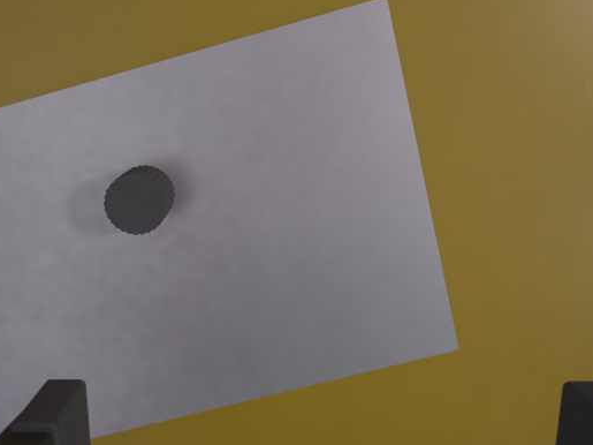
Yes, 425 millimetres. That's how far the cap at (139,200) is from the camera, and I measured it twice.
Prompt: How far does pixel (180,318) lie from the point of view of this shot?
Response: It's 497 millimetres away.

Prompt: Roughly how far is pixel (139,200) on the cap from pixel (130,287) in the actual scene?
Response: I get 100 millimetres.

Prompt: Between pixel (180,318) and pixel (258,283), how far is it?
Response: It comes to 78 millimetres.

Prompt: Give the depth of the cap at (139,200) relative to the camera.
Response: Depth: 425 millimetres.

